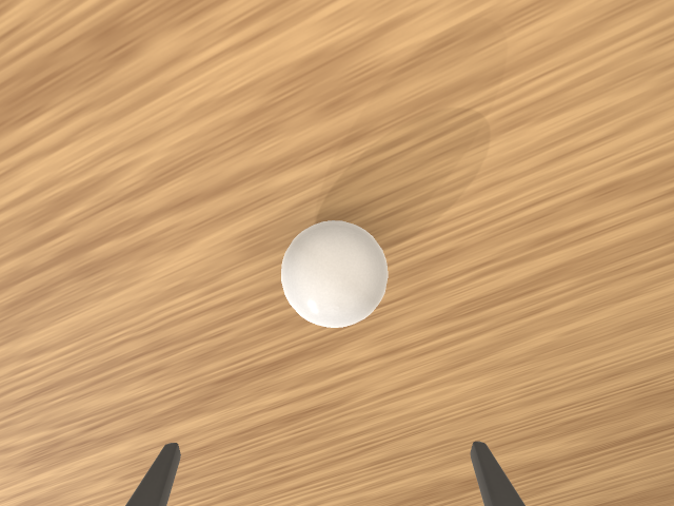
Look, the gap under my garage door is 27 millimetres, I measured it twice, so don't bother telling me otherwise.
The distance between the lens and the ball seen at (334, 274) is 159 millimetres.
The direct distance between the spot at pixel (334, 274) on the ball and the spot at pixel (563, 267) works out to 109 millimetres.
